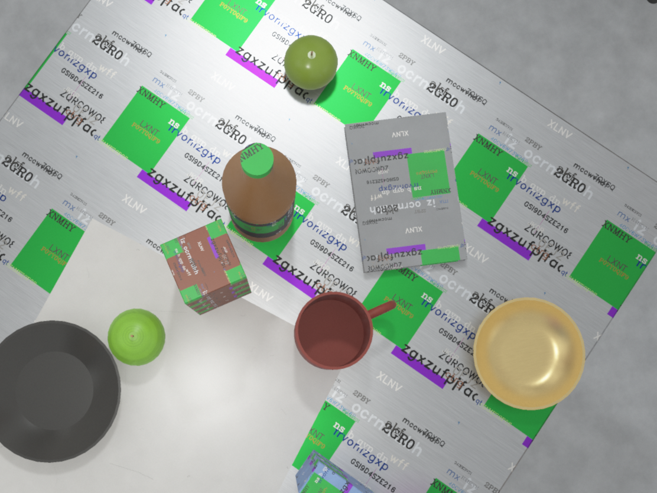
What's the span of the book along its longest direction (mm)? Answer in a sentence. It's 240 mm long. Along its longest axis, the book measures 240 mm.
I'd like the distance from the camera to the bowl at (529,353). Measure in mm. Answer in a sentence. The range from the camera to the bowl at (529,353) is 1633 mm.
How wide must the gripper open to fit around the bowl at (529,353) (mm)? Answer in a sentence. The bowl at (529,353) has a width of 173 mm.
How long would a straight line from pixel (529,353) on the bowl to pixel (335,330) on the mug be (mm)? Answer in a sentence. From pixel (529,353) on the bowl to pixel (335,330) on the mug it is 307 mm.
